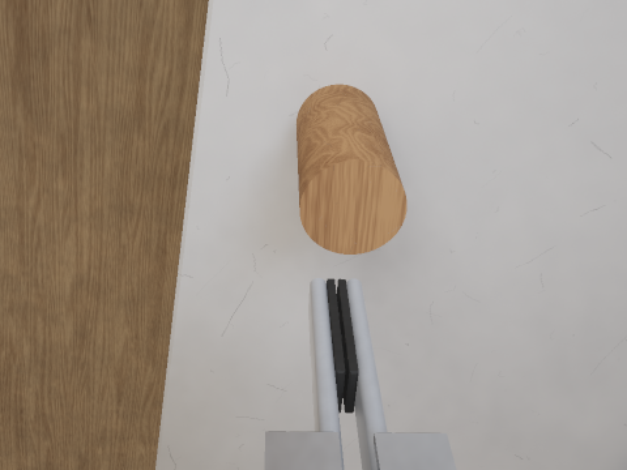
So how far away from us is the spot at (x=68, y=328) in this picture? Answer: 150.9 cm
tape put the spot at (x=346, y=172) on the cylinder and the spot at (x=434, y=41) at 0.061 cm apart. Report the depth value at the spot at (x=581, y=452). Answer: 39.2 cm
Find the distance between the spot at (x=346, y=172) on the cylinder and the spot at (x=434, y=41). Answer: That 0.061 cm doesn't fit this picture. I'd estimate 8.8 cm.
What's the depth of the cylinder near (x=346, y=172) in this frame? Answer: 20.3 cm
